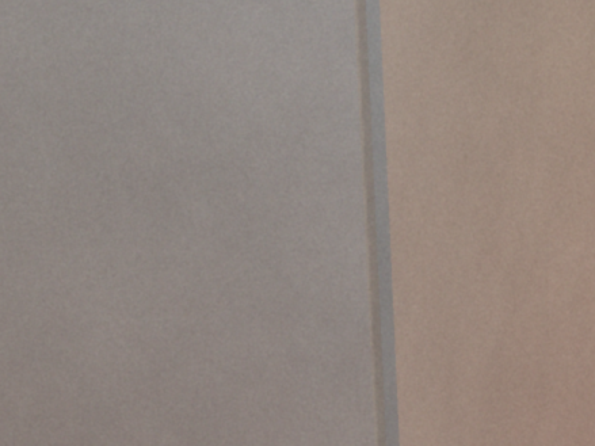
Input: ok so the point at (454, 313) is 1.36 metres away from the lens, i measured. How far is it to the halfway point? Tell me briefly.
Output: That would be 0.68 metres.
